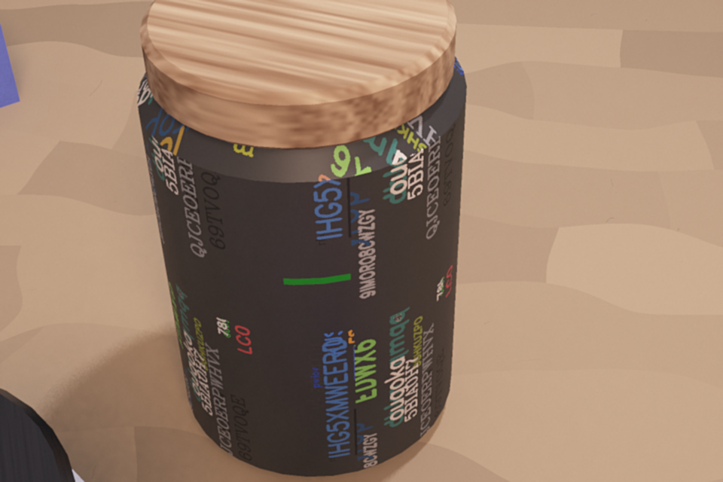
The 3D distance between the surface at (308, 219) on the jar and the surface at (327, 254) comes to 1.2 cm.
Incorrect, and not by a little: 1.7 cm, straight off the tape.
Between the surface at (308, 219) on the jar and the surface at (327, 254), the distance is 1.7 cm.
